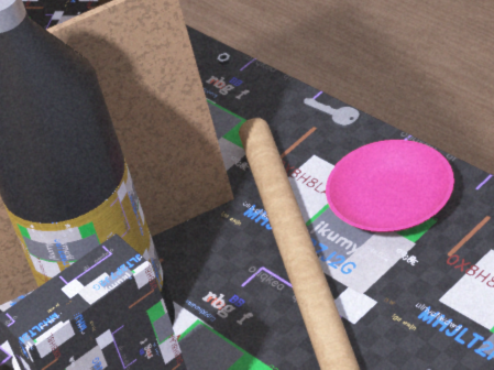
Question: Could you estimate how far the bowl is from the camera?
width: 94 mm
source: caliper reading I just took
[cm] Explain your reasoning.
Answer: Physical size = 9.4 cm (your figure)
Edges: (326, 186), (452, 186)
Apparent size = 452 - 326 = 126 px
Focal length: about 1530 px
Distance = focal length * physical size / apparent size = 1530 * 9.4 / 126 = 114.1 cm
